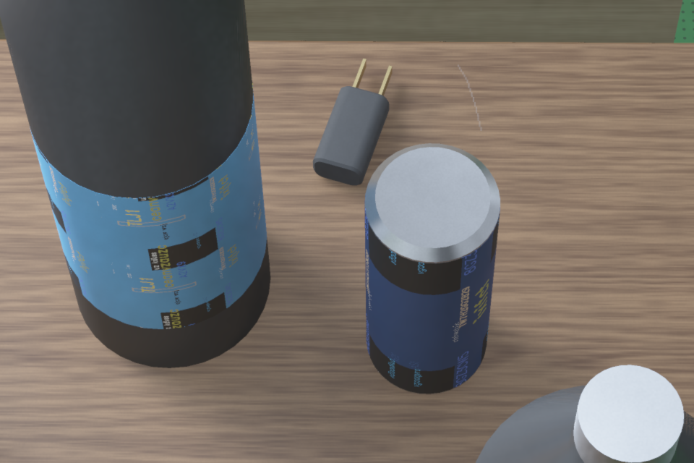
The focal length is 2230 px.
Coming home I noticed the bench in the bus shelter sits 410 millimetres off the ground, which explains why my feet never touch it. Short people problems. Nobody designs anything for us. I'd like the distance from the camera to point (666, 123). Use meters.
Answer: Point (666, 123) sits about 1.036 metres away.
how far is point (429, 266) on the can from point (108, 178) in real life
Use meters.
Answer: About 0.129 metres.
